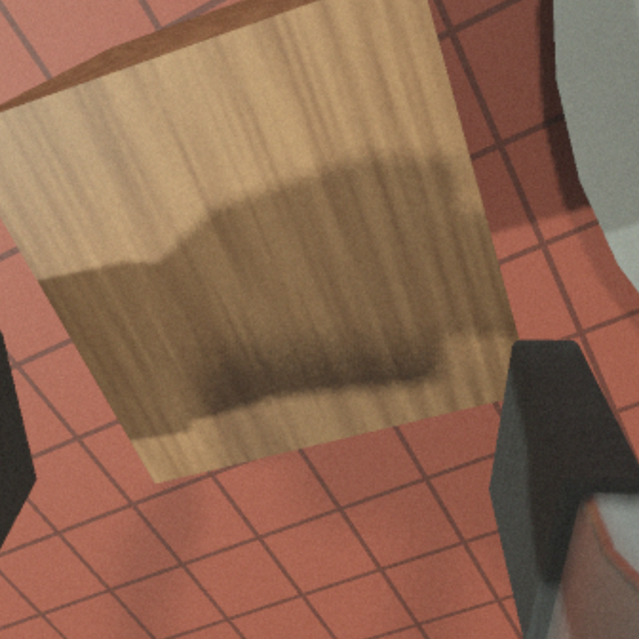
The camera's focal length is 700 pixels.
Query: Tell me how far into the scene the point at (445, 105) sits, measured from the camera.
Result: 3 inches
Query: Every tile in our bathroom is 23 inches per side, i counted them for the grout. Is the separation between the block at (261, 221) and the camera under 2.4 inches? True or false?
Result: false
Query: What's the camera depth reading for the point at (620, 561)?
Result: 2.4 inches
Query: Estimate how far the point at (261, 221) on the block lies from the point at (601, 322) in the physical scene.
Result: 3.9 inches
